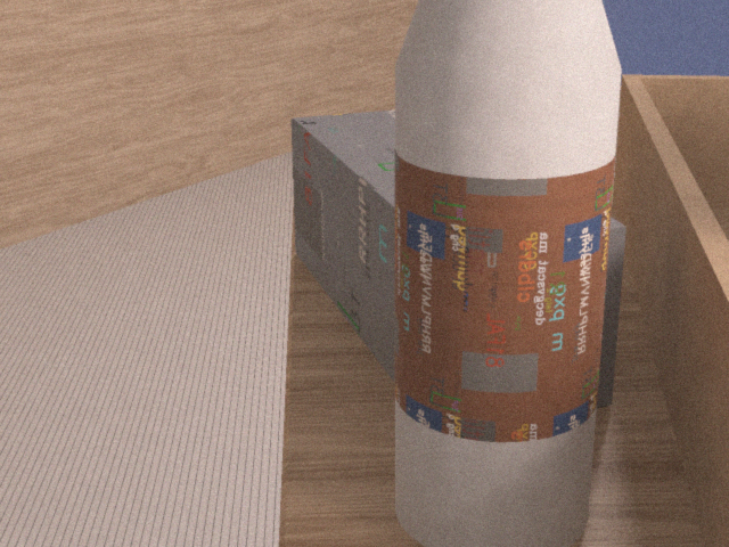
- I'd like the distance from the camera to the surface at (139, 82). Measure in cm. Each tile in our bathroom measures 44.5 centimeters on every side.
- approx. 332.3cm
